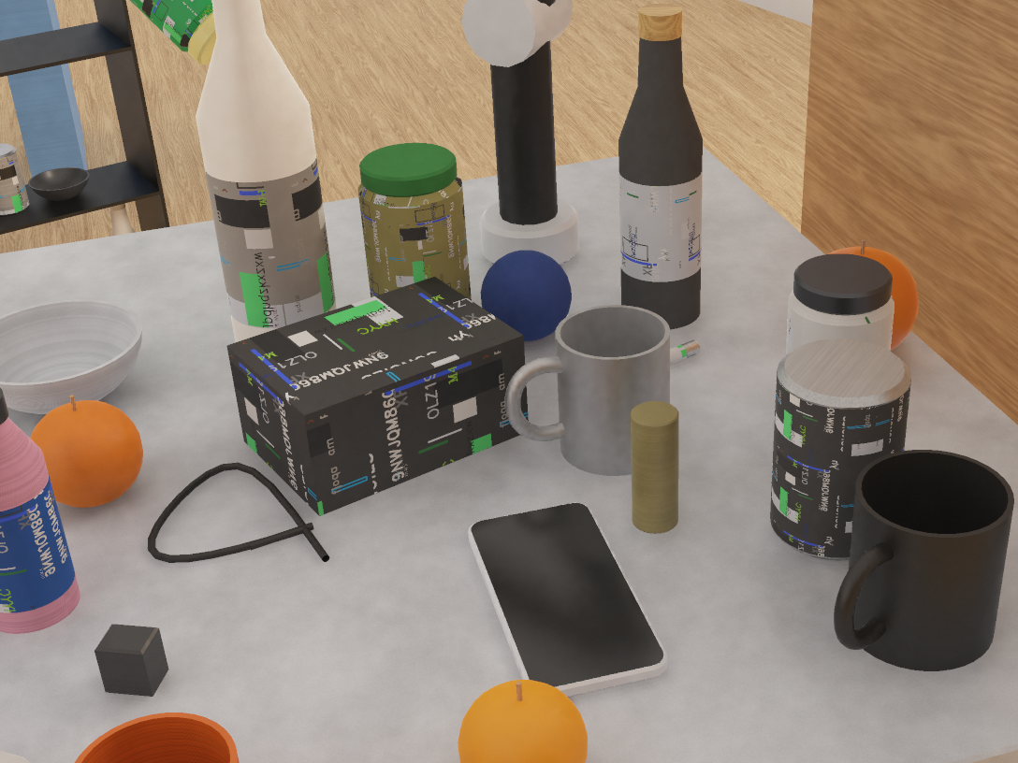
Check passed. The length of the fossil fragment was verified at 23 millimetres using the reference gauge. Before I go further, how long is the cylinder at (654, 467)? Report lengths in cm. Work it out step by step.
Distance from the camera ~ 86.2 cm
Edge pixels: (654, 401), (654, 533)
Size in the image = 533 - 401 = 132 px
Focal length ~ 1470 px
Actual size = distance from the camera * size in the image / focal length = 86.2 * 132 / 1470 = 7.7 cm
